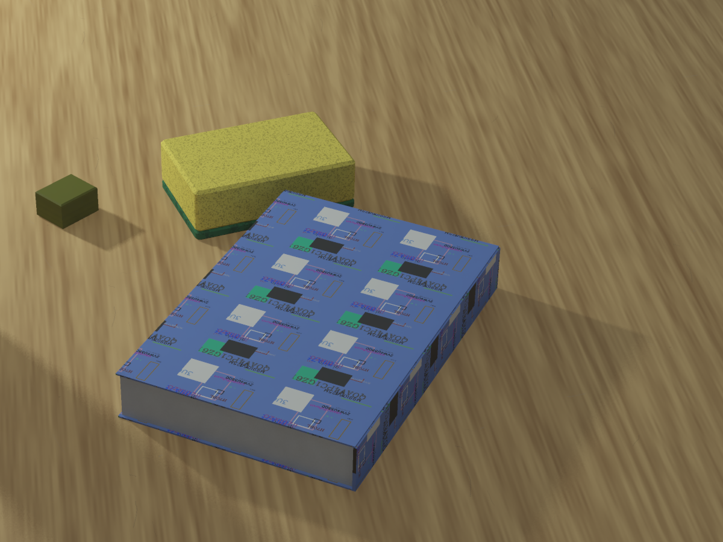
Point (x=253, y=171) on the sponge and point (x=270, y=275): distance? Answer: It's about 110 mm.
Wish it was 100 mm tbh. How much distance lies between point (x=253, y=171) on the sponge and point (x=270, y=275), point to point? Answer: Approximately 110 mm.
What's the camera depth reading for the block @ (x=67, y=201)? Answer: The camera is 1260 mm from the block @ (x=67, y=201).
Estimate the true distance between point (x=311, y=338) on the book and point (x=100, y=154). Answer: Straight line: 290 mm.
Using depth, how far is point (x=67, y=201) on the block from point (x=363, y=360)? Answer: The distance is about 259 mm.
